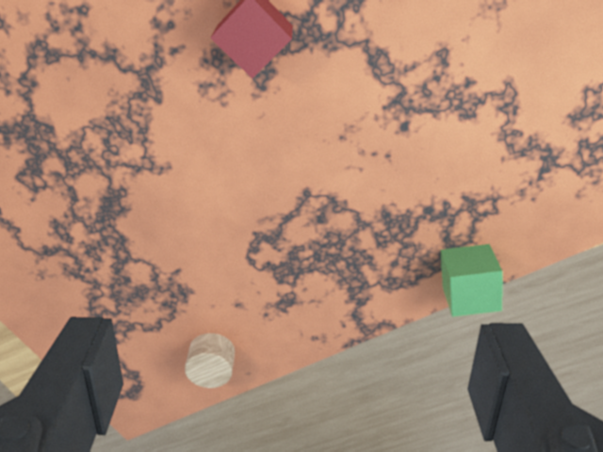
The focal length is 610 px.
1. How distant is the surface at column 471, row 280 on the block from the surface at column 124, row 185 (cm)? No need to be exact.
It comes to 25 cm.
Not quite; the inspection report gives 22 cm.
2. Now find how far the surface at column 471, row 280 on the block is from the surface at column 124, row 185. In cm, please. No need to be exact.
22 cm, going by the figure you gave.
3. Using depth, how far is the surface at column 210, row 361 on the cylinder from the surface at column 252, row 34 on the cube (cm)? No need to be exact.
Straight line: 23 cm.
